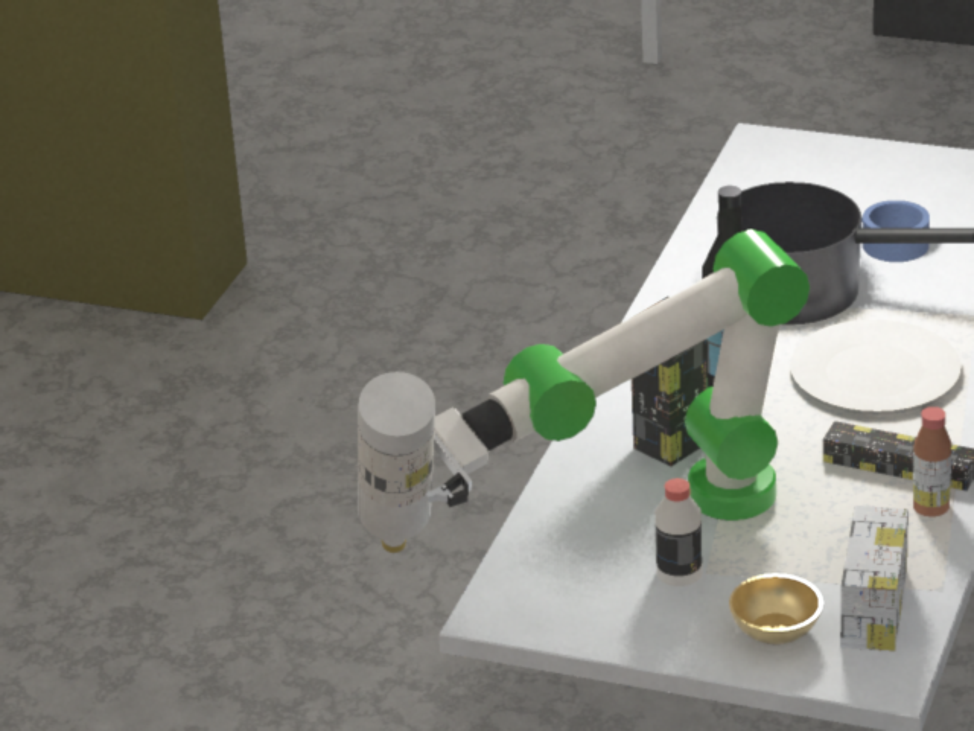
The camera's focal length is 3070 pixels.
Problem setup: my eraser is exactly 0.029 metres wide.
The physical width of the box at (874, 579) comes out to 0.07 metres.
